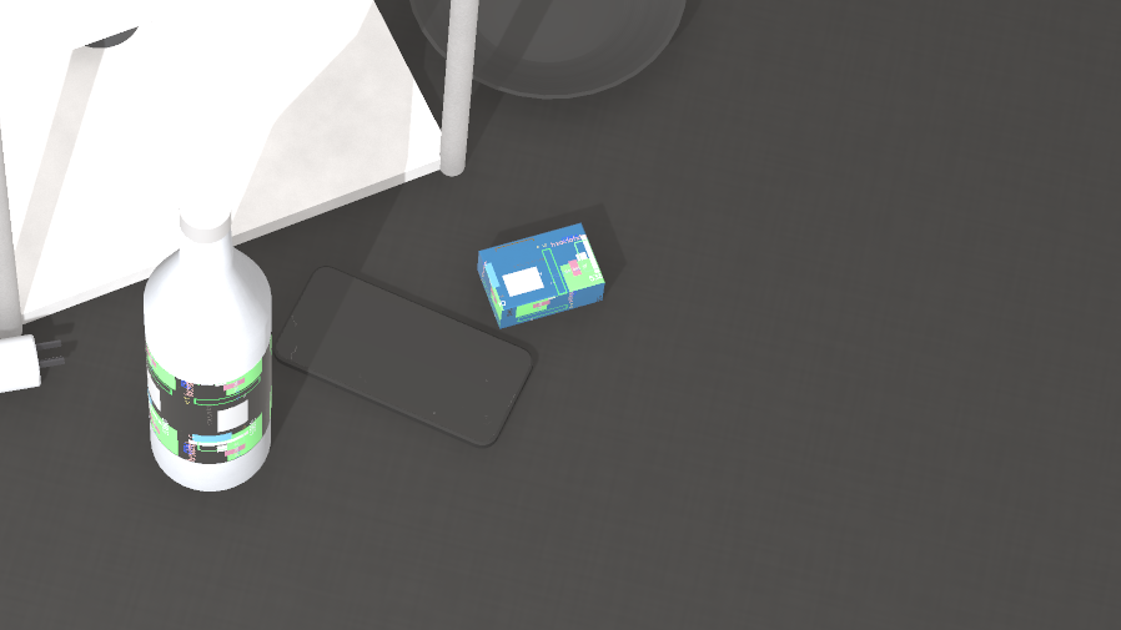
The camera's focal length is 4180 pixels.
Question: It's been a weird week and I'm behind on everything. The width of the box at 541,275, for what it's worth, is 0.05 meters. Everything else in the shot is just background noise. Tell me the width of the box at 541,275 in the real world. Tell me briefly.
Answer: 0.05 meters, going by the figure you gave.

